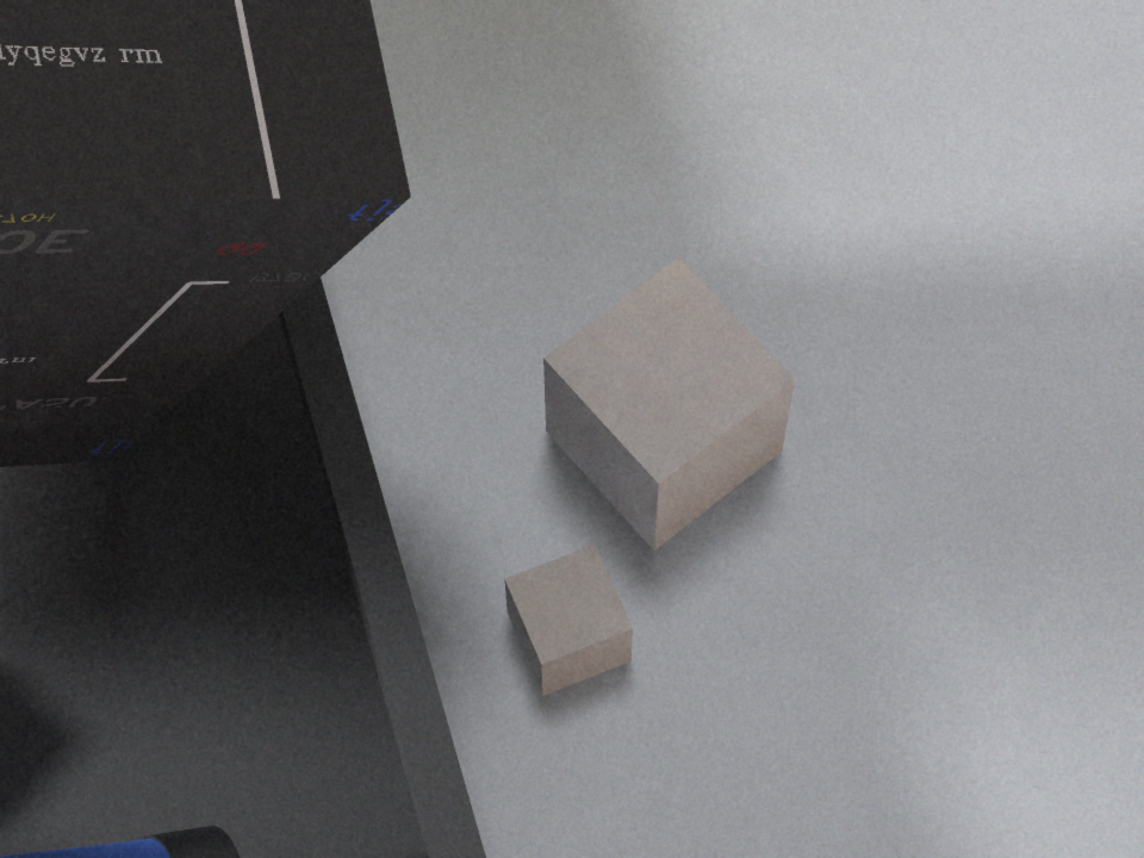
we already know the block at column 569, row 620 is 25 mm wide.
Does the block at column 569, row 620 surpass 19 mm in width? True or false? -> true
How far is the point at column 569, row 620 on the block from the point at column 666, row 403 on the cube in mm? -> 54 mm
